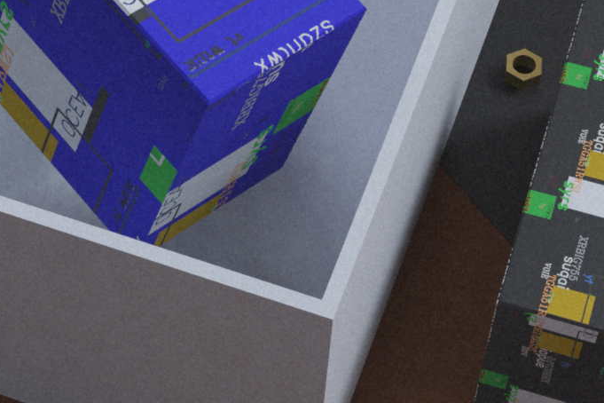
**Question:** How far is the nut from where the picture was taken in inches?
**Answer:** 32.3 in

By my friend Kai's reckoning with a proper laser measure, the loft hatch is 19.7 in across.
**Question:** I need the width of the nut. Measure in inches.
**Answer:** 0.5 in

